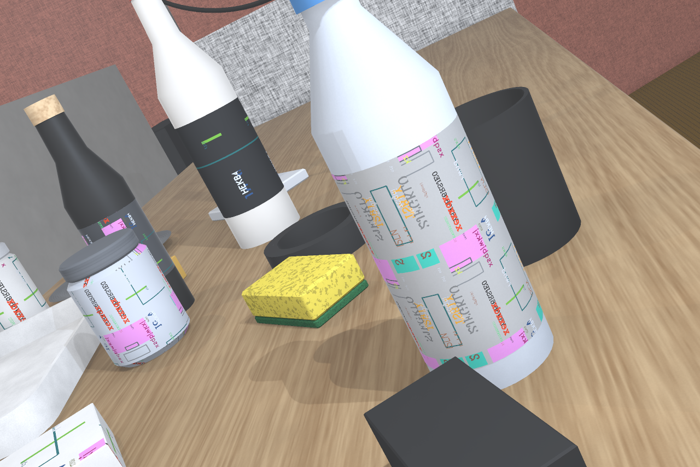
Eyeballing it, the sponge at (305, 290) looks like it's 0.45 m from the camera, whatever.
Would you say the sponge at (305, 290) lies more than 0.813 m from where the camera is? no
